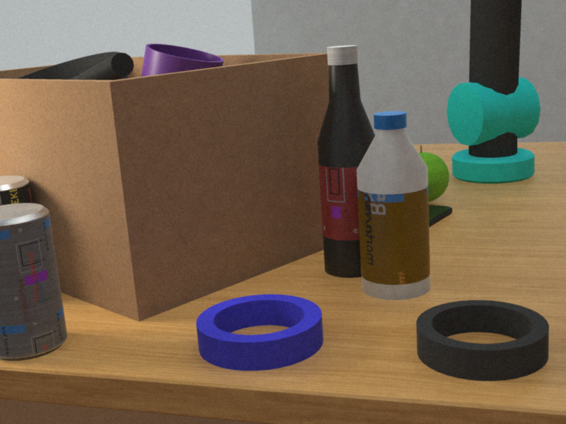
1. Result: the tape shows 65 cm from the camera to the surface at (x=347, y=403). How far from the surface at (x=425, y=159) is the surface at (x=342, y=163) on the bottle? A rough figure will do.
36 cm
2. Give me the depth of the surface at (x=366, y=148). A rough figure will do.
90 cm
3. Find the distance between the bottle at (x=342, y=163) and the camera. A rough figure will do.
90 cm
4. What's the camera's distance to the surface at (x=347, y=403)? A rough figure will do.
65 cm
